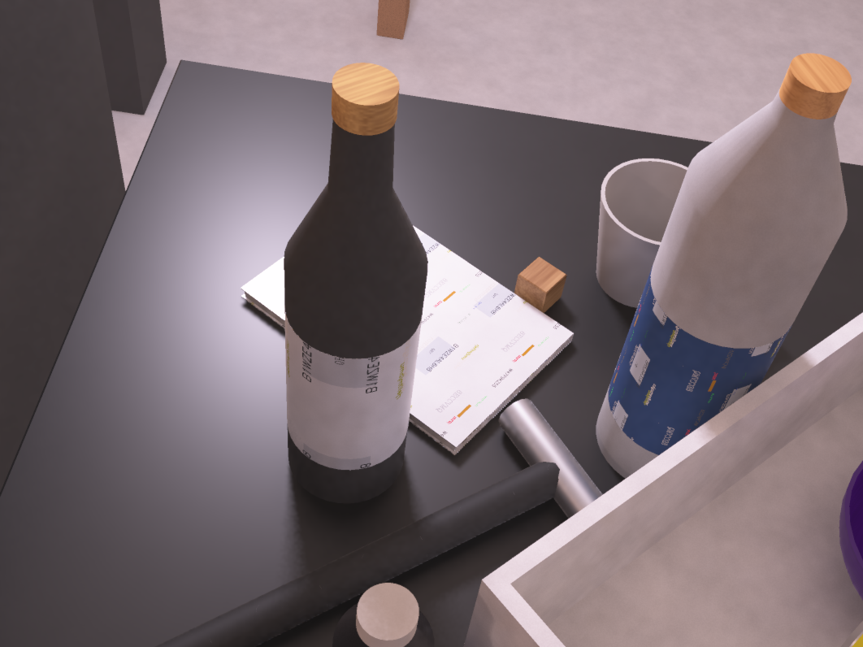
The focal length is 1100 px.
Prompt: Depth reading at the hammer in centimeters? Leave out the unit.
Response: 64.4

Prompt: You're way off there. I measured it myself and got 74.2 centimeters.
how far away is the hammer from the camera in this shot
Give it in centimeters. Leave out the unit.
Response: 74.2

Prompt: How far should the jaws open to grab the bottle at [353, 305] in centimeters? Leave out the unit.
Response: 8.4

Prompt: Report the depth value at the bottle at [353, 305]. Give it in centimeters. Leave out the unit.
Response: 63.8

